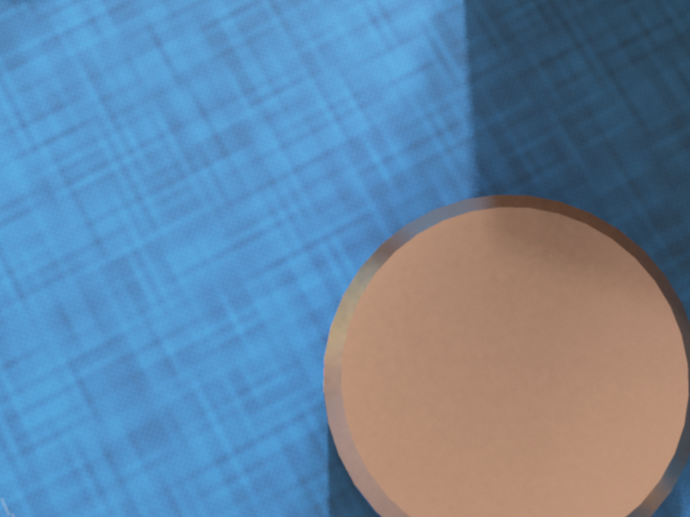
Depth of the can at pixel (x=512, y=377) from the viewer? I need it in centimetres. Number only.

26.6

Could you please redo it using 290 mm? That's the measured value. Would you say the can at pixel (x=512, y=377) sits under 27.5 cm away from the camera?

no

